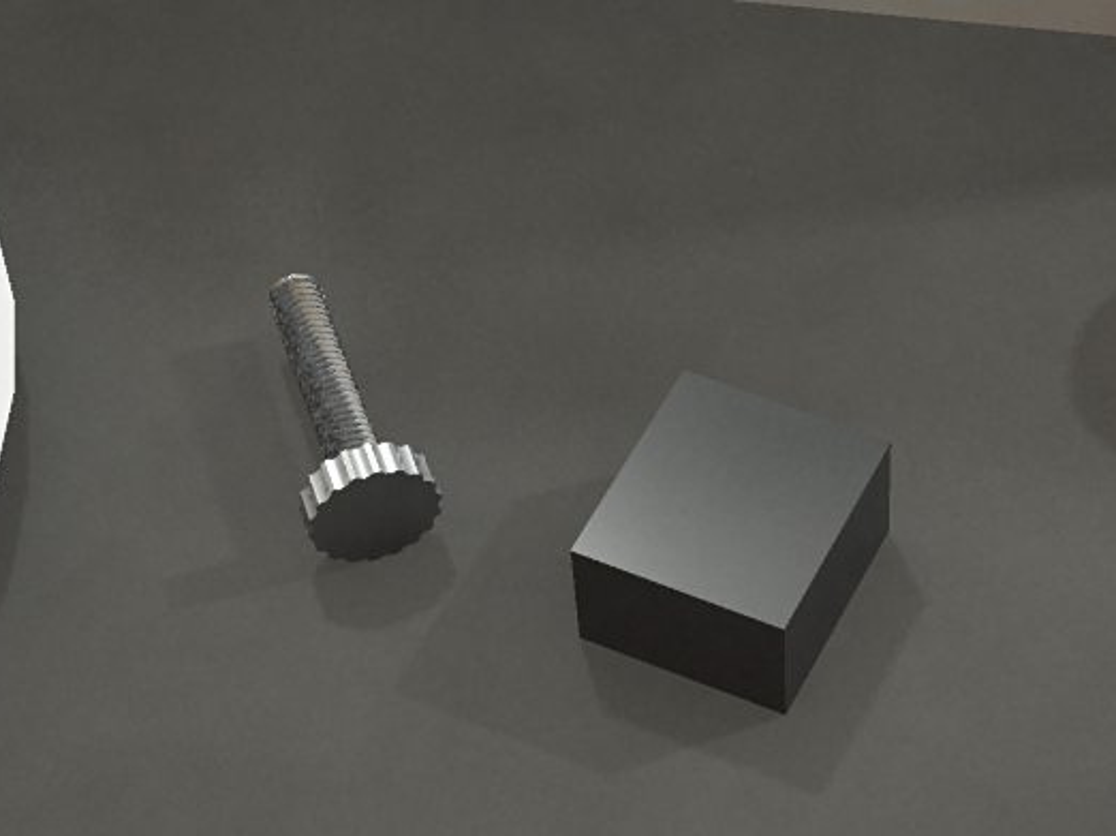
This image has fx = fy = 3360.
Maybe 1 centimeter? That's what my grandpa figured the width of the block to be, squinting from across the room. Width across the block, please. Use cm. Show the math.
Distance from the camera ≈ 57.5 cm
Opposite edges: (609, 492), (857, 586)
Size in pixels = √((857 - 609)² + (586 - 492)²) = 265 px
Physical size = distance from the camera · size in pixels / focal length = 57.5 · 265 / 3360 = 4.5 cm
